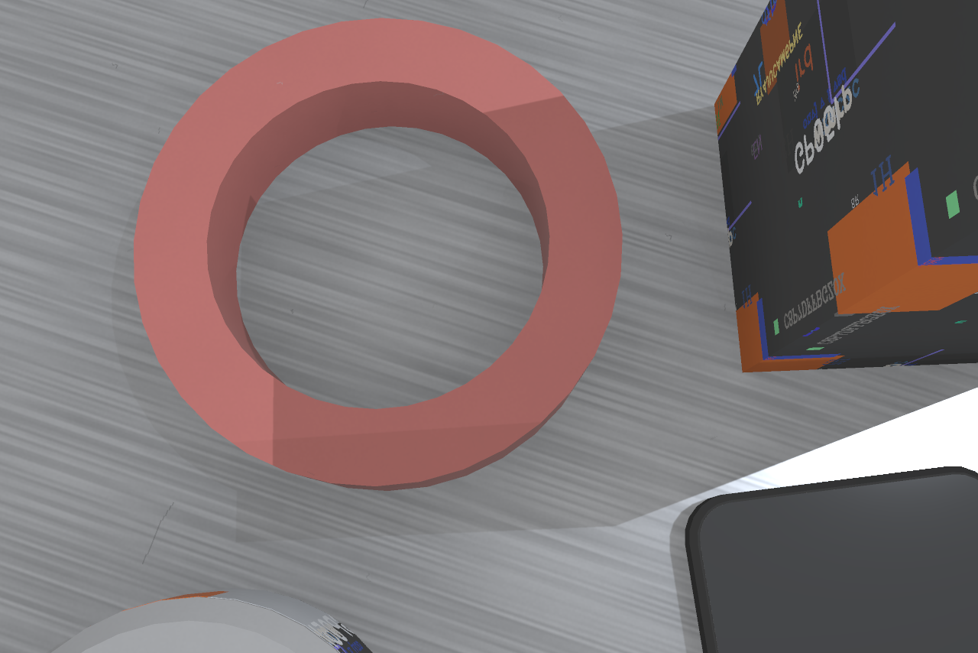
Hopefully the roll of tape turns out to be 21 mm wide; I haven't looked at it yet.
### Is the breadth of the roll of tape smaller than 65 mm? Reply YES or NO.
NO

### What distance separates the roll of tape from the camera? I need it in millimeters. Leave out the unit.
214

